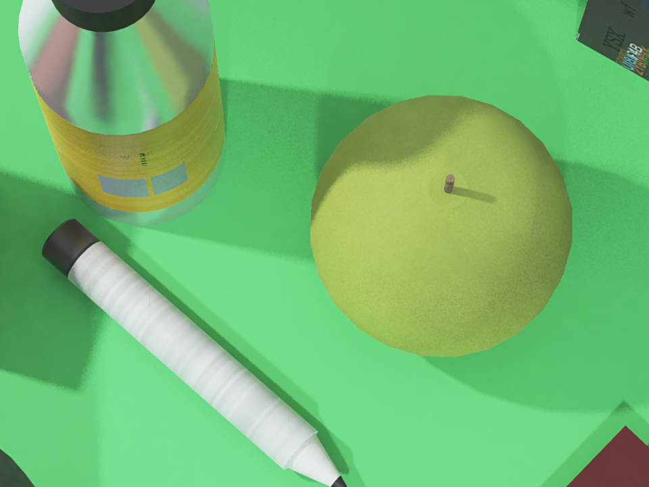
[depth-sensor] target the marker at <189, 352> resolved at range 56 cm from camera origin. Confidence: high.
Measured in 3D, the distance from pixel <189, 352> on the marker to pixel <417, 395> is 6.4 cm.
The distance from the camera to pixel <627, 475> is 55.6 cm.
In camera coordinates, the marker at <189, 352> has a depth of 56 cm.
